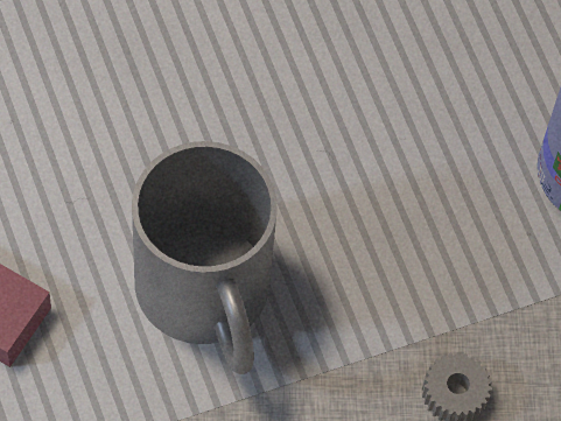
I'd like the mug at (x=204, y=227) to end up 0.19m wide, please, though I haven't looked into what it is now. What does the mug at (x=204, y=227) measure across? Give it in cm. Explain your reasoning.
Depth ≈ 112.4 cm
Edge pixels: (133, 248), (271, 262)
Size in pixels = √((271 − 133)² + (262 − 248)²) = 139 px
Focal length ≈ 2280 px
Physical size = depth × size in pixels ÷ focal length = 112.4 × 139 ÷ 2280 = 6.9 cm
